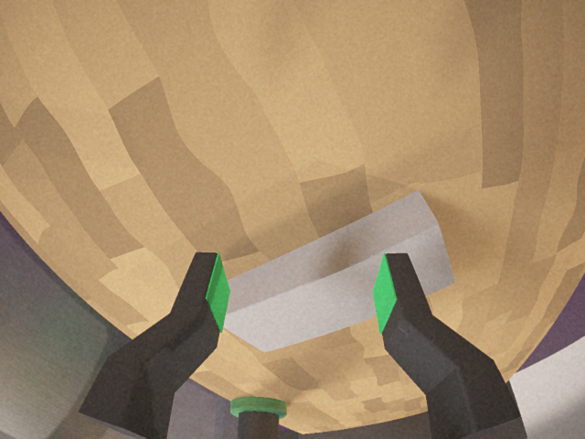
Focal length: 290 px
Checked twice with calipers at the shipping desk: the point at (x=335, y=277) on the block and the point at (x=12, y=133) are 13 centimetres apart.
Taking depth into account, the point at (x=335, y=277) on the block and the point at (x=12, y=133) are 13 centimetres apart.
